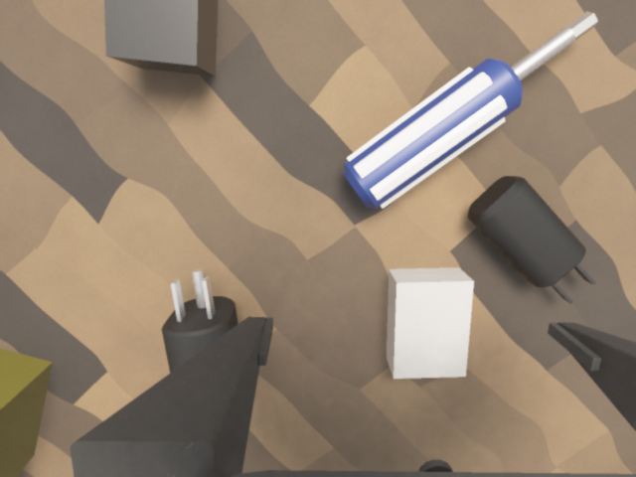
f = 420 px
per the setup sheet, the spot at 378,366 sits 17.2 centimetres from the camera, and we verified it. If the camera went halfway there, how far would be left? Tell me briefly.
It works out to 8.6 centimetres.
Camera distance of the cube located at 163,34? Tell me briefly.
The distance from the camera to the cube located at 163,34 is 11.5 centimetres.
